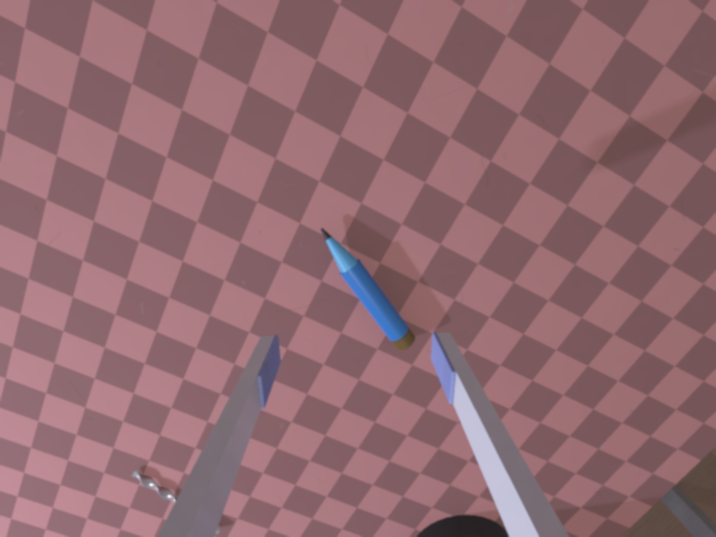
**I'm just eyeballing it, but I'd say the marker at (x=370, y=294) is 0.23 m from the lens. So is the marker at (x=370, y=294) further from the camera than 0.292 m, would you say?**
no

